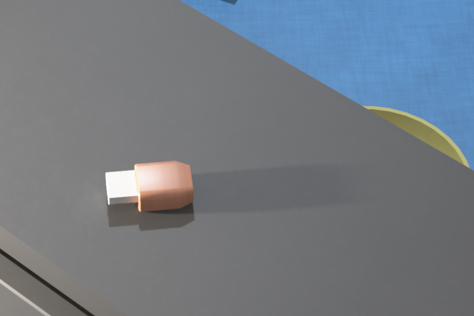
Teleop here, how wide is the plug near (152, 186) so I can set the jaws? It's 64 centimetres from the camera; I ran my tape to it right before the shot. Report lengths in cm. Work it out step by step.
Depth ≈ 64.0 cm (as stated)
Opposite edges: (147, 163), (151, 210)
Apparent size = √((151 − 147)² + (210 − 163)²) = 47 px
Focal length ≈ 1610 px
Actual size = depth × apparent size / focal length = 64.0 × 47 / 1610 = 1.9 cm
